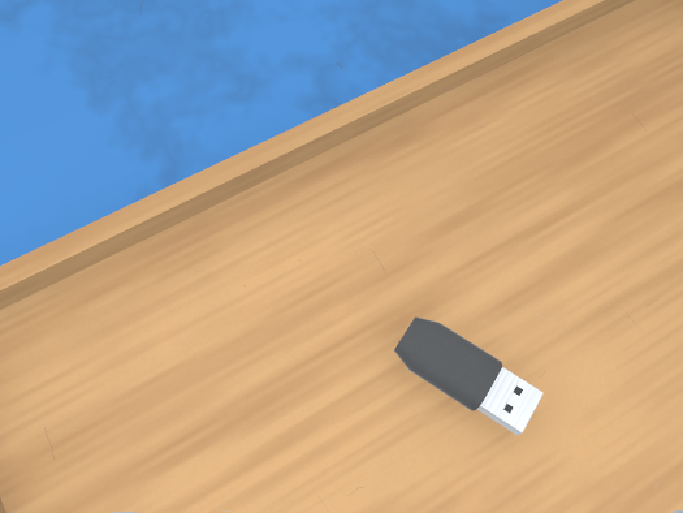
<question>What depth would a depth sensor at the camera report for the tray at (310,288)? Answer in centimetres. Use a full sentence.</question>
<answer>The tray at (310,288) sits 18.5 centimetres from the camera.</answer>
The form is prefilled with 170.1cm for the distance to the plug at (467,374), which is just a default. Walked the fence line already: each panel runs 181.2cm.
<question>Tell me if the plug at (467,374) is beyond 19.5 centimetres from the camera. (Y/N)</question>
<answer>N</answer>
